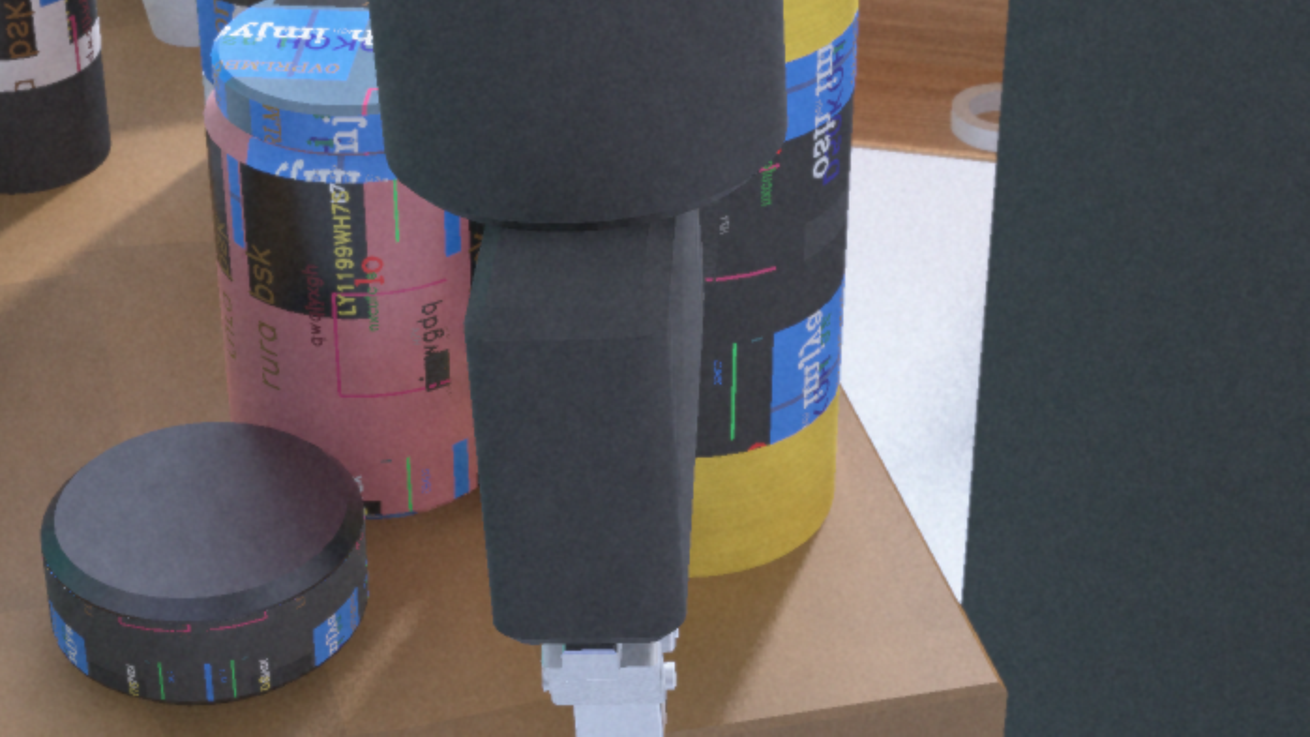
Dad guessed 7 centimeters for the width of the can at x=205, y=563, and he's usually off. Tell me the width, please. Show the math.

Depth ≈ 69.7 cm
Endpoints: (45, 583), (363, 543)
Span in the image = √((363 - 45)² + (583 - 543)²) = 321 px
Focal length ≈ 2690 px
True span = depth × span in the image / focal length = 69.7 × 321 / 2690 = 8.3 cm
